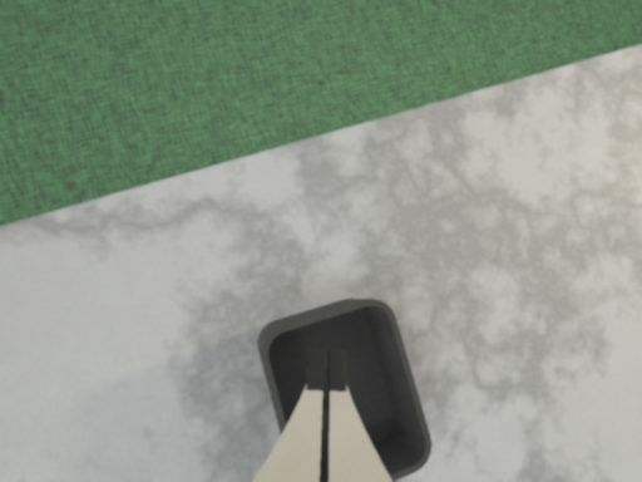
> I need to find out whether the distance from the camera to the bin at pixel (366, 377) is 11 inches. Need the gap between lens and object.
Close to 11.5 inches.
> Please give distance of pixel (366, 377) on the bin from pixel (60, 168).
Approximately 36.7 inches.
